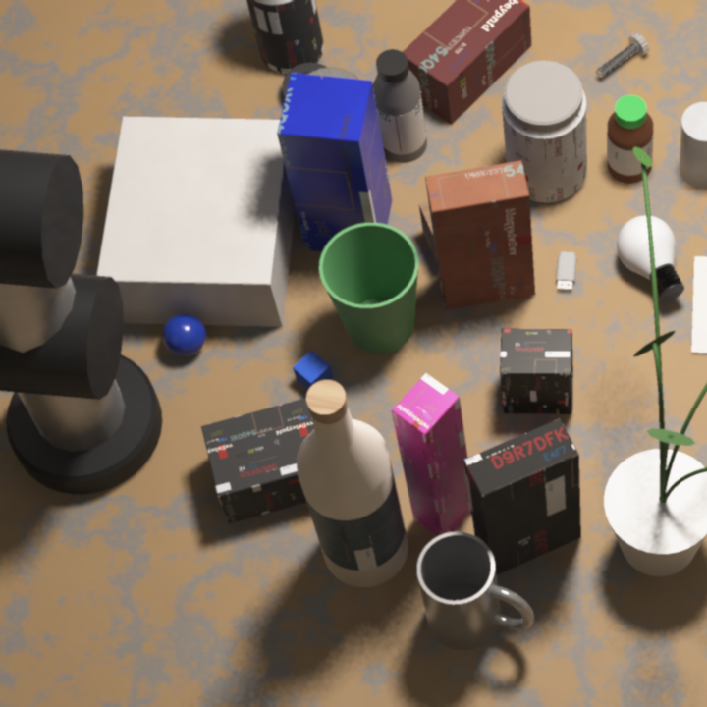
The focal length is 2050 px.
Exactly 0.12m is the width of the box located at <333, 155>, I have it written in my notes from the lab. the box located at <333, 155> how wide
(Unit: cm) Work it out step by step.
Real size = 12.0 cm (from the question)
So the width is 12.0 cm.
